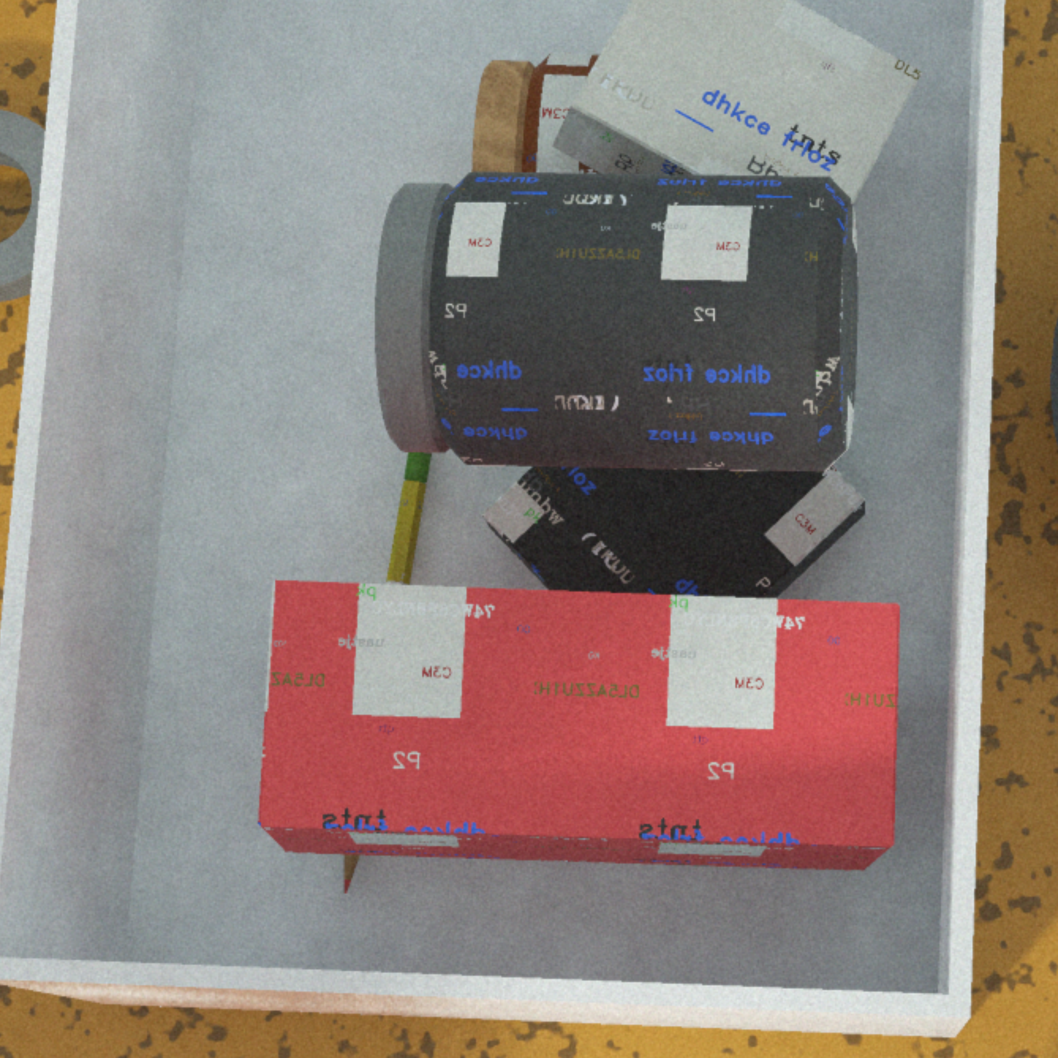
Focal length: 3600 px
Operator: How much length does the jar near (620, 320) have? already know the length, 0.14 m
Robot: 0.14 m
